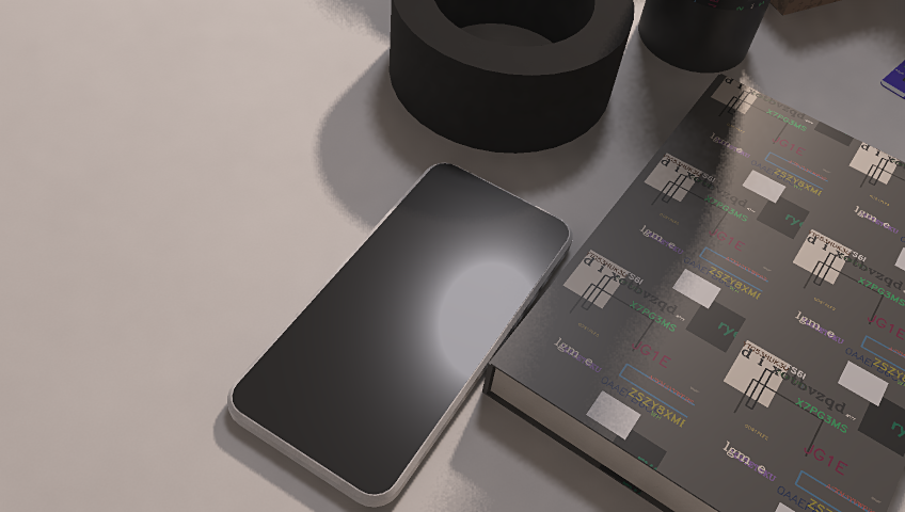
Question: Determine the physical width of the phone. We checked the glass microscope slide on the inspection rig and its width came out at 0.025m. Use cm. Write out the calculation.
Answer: Depth: about 34.0 cm
Opposite edges: (332, 274), (479, 377)
Span in pixels = sqrt((479 - 332)^2 + (377 - 274)^2) = 179 px
Focal length: about 880 px
Real span = depth * span in pixels / focal length = 34.0 * 179 / 880 = 6.9 cm
